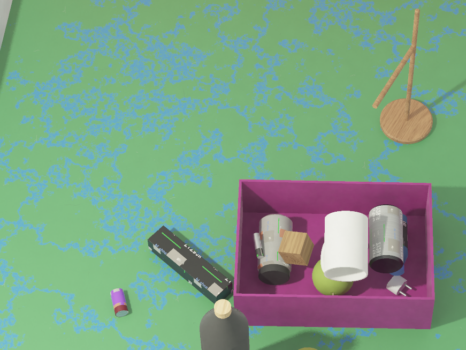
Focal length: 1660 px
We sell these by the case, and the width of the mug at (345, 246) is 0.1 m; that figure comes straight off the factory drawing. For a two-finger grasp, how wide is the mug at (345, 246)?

0.1 m

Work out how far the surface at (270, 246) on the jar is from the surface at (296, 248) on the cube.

0.09 m

